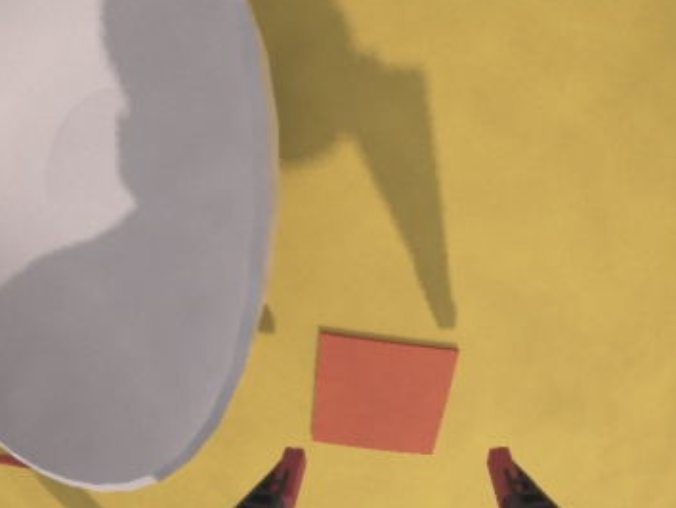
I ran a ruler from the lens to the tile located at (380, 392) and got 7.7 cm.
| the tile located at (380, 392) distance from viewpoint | 7.7 cm |
